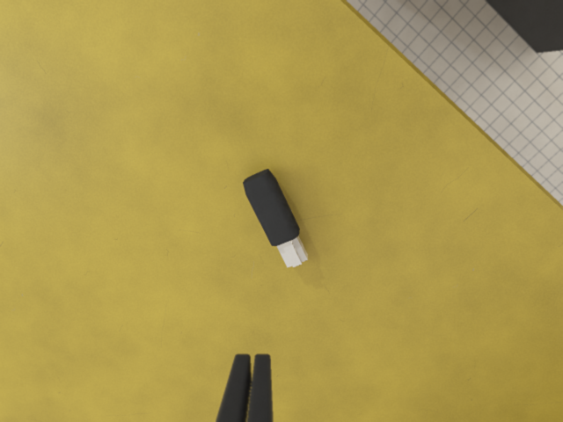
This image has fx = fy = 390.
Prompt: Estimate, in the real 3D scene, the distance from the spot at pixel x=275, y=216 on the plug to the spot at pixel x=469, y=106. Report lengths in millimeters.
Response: 845

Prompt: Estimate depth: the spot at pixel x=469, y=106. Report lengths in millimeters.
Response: 881

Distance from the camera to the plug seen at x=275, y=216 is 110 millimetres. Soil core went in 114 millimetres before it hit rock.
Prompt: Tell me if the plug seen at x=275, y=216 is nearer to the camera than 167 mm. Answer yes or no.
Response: yes

